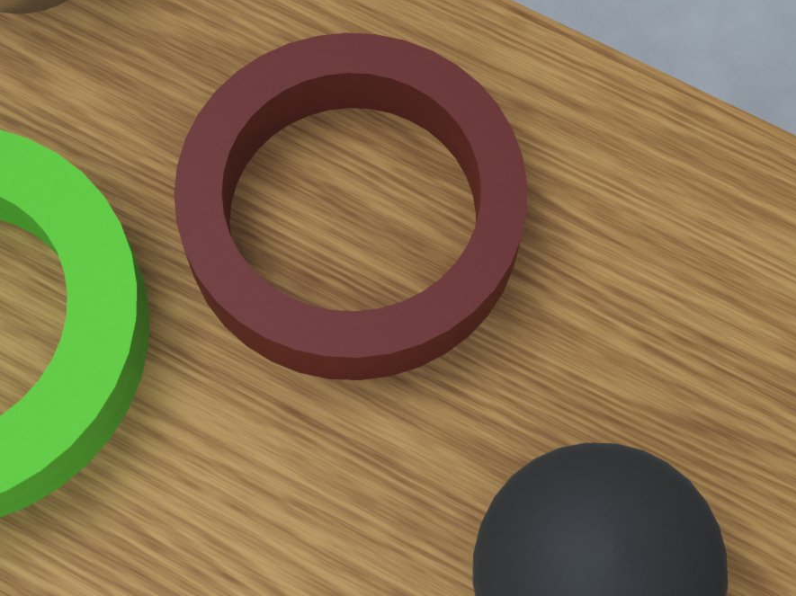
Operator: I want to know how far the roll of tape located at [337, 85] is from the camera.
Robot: The camera is separated from the roll of tape located at [337, 85] by 440 millimetres.
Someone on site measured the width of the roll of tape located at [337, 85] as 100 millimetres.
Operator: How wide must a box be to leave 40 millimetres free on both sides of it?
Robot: Going by the figure you gave, it's 180 millimetres.
